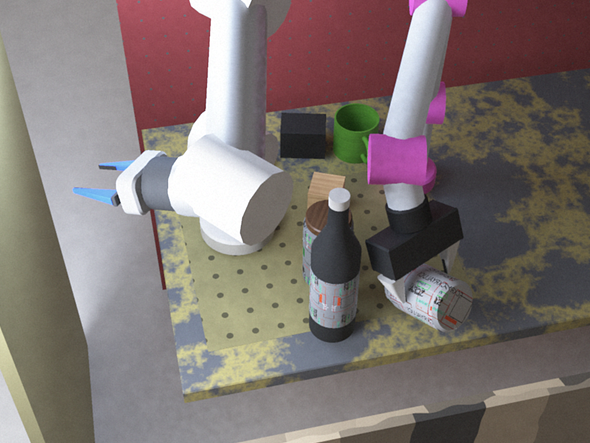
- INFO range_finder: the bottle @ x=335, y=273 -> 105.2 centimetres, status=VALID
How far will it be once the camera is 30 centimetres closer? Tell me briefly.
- Going by the figure you gave, it's 75.2 centimetres.
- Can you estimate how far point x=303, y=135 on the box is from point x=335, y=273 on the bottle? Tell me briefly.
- 36.1 centimetres
